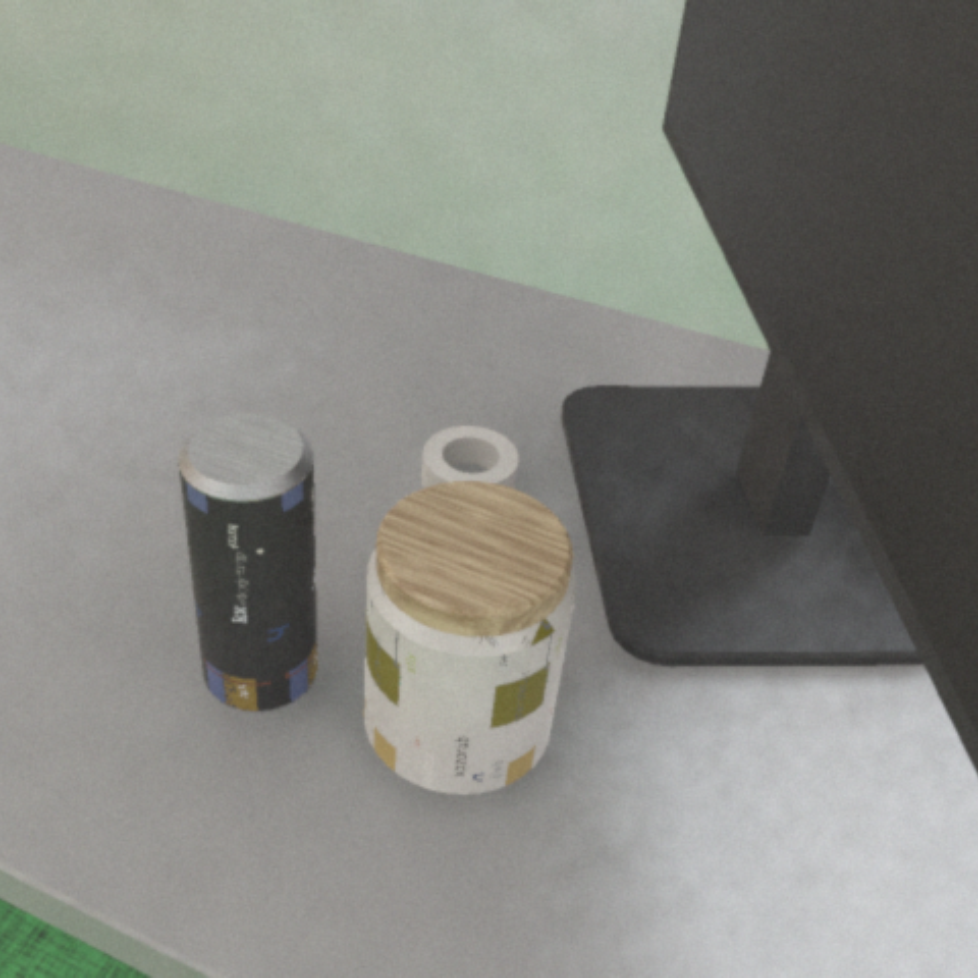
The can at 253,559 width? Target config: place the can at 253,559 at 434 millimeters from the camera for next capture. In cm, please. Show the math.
Depth ≈ 48.2 cm
Endpoints: (191, 565), (315, 561)
Size in the image = √((315 − 191)² + (565 − 561)²) = 124 px
Focal length ≈ 1170 px
True size = depth × size in the image / focal length = 48.2 × 124 / 1170 = 5.1 cm
